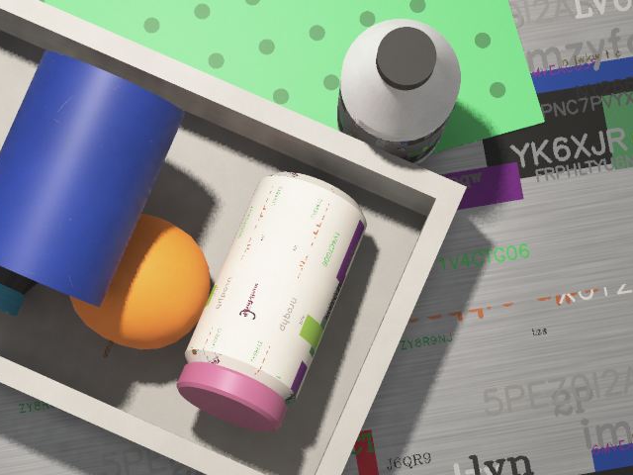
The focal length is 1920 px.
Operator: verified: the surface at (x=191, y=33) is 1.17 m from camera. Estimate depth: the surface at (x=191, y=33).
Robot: 1.17 m.
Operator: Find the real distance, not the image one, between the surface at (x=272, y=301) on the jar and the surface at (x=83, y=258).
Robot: It comes to 0.118 m.
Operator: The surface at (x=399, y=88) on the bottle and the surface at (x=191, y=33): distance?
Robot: I get 0.212 m.
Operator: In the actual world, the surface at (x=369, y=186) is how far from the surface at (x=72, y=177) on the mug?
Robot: I get 0.213 m.
